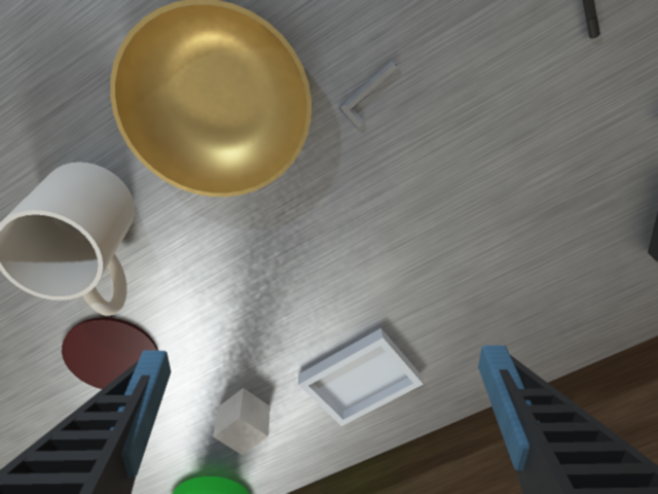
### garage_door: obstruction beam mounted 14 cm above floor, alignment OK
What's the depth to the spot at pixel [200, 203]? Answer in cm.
42

